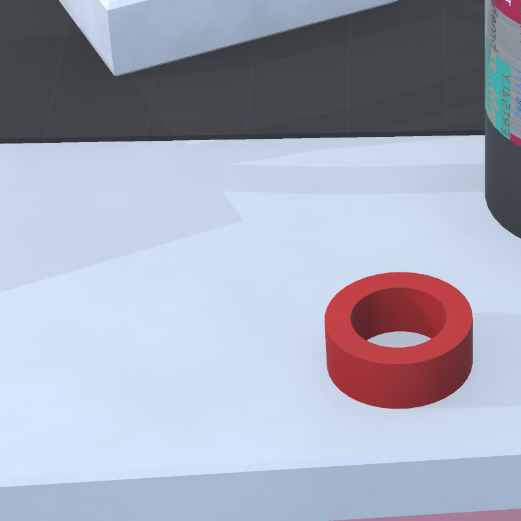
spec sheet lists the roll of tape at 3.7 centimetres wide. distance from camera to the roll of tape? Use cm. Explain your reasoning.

True size = 3.7 cm (given)
Endpoints: (325, 340), (472, 340)
Apparent size = 472 - 325 = 147 px
Focal length: about 2390 px
Depth = focal length * true size / apparent size = 2390 * 3.7 / 147 = 60.2 cm
